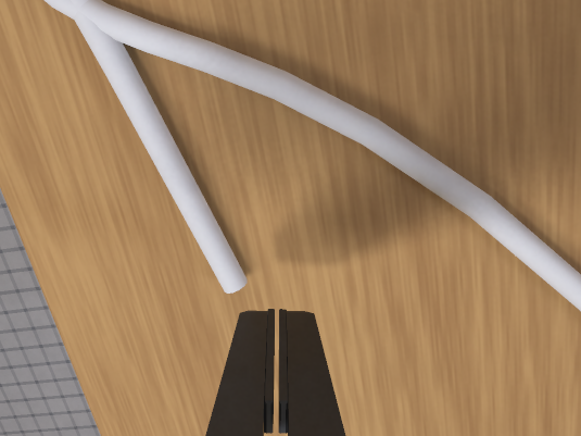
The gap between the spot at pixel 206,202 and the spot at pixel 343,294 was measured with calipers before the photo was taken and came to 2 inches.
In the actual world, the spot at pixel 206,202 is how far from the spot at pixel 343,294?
2 inches
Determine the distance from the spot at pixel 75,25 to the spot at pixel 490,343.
6 inches
